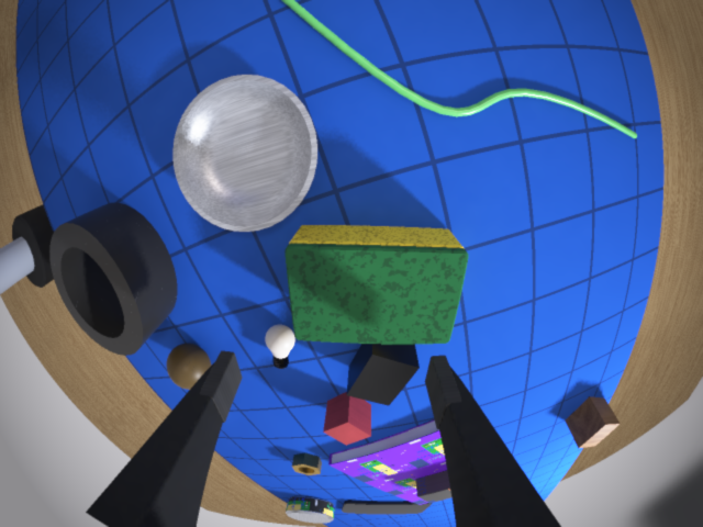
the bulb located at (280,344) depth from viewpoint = 18 centimeters.
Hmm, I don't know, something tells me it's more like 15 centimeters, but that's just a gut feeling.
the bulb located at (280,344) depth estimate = 18 centimeters.
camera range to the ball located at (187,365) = 19 centimeters.
